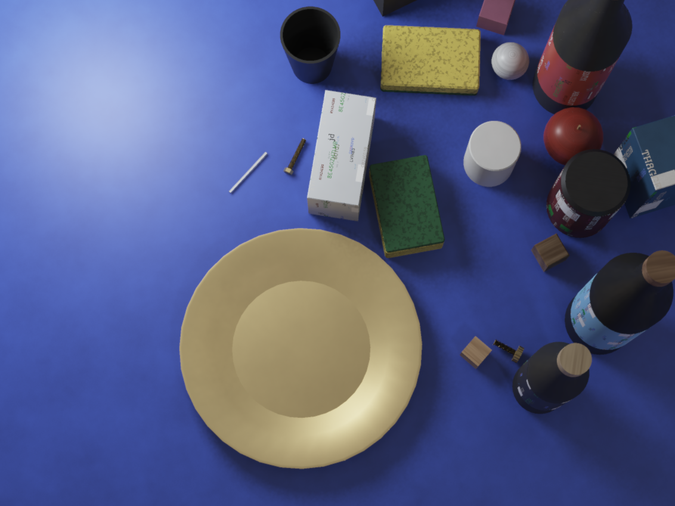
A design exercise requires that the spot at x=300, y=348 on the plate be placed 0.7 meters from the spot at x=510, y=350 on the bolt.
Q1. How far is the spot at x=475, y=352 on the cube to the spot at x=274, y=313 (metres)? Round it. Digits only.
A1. 0.2

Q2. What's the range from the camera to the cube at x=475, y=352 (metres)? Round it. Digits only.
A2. 1.4

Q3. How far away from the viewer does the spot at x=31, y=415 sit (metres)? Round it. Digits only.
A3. 1.5

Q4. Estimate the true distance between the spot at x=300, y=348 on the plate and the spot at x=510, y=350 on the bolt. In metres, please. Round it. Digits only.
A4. 0.2

